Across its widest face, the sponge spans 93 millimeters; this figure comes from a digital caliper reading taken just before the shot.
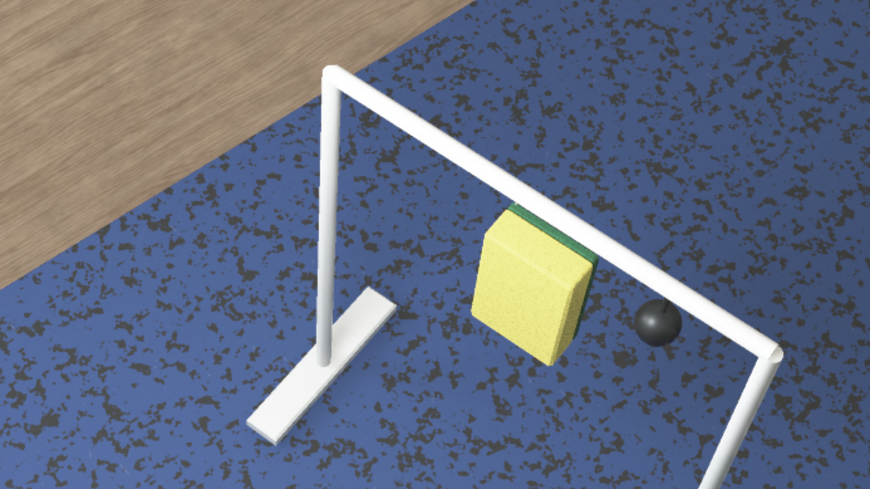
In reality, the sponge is 93 millimeters wide.
